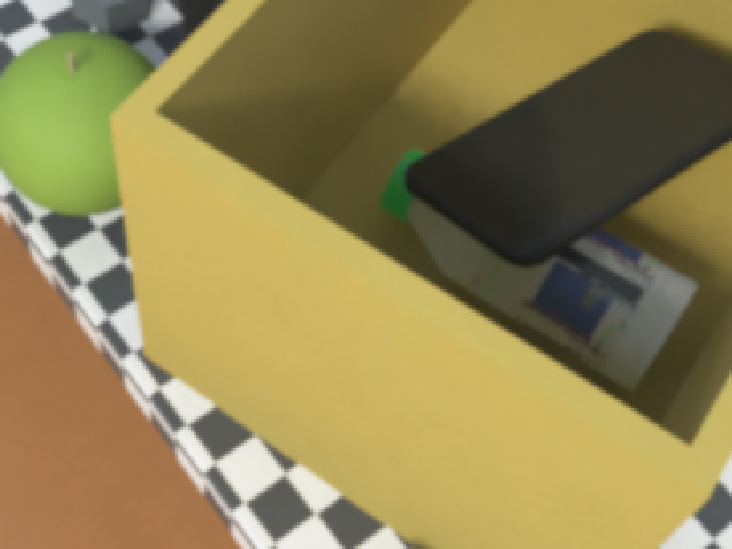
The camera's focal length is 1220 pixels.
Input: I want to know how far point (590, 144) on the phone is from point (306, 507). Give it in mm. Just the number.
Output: 187
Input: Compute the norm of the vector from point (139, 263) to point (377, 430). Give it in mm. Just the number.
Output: 105
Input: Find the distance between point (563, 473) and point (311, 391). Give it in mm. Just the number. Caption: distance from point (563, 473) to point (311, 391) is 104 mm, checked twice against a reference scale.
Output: 104
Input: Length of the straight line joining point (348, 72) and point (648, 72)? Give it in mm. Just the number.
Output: 136
